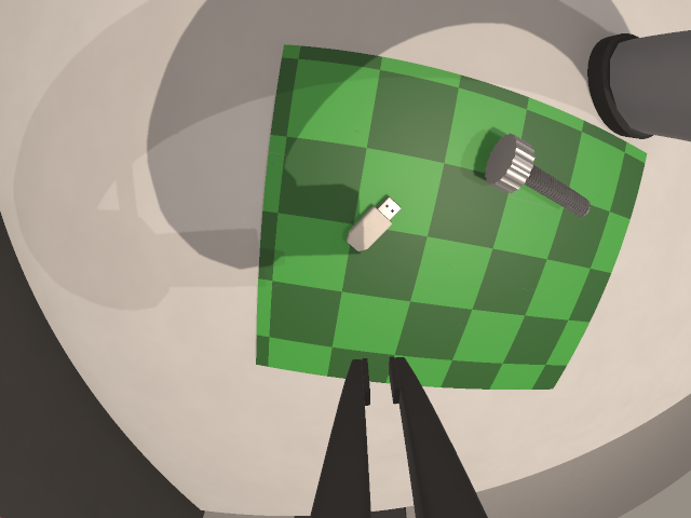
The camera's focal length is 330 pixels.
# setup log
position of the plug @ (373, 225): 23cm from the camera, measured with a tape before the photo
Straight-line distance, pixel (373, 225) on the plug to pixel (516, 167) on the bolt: 10.5cm.
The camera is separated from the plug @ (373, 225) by 23cm.
